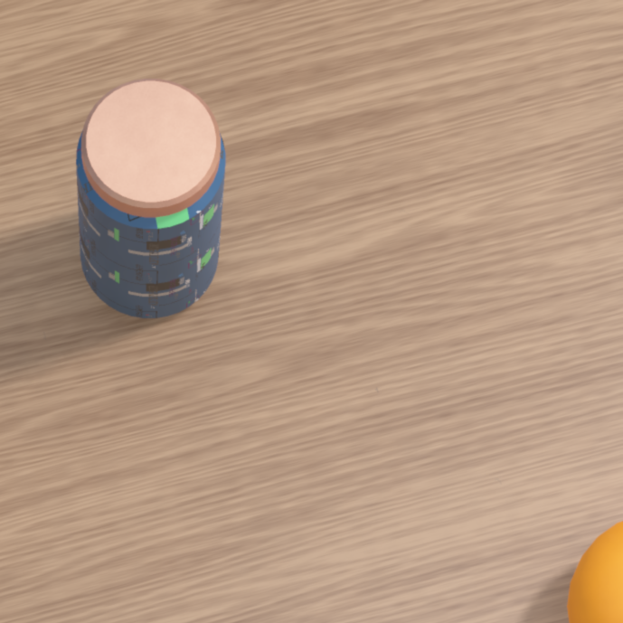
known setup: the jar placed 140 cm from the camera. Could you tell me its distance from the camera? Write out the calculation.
Distance from the camera = 140.0 cm (your figure)
Answer: 140.0 cm
